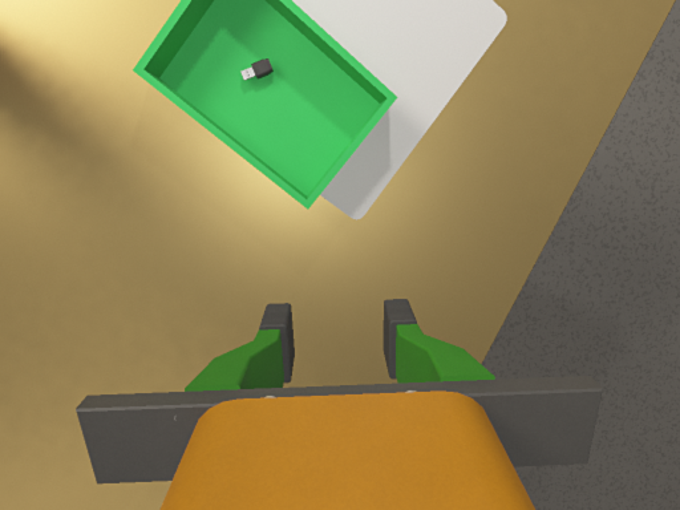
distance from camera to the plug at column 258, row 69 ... 40.5 centimetres
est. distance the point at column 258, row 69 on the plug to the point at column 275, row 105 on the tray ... 3.6 centimetres
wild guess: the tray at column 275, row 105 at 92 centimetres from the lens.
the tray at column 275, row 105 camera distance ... 42.3 centimetres
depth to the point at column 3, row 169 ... 41.9 centimetres
